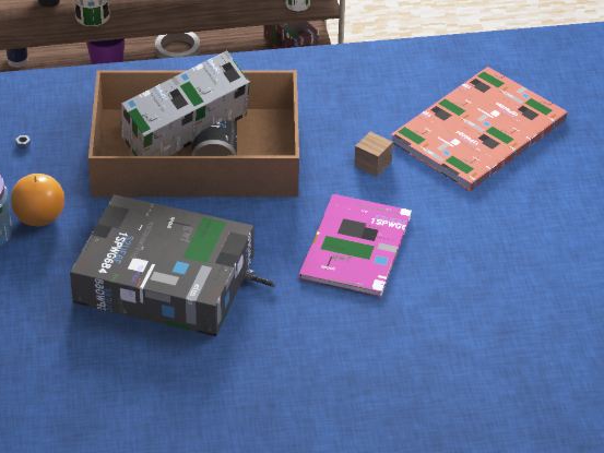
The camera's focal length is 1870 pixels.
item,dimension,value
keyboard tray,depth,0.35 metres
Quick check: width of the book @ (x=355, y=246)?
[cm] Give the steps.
Depth ≈ 261.4 cm
Edge pixels: (318, 231), (394, 259)
Size in the image = √((394 − 318)² + (259 − 231)²) = 81 px
Actual size = depth × size in the image / focal length = 261.4 × 81 / 1870 = 11.3 cm
